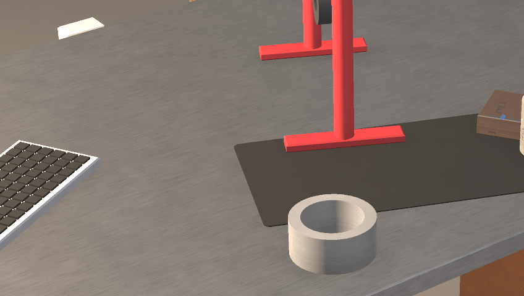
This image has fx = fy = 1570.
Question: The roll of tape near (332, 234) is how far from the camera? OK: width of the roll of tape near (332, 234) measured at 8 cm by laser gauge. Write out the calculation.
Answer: Physical span: about 8.0 cm, as given
Opposite edges: (288, 234), (376, 234)
Apparent span = 376 - 288 = 88 px
Distance = focal length * physical span / apparent span = 1570 * 8.0 / 88 = 142.7 cm
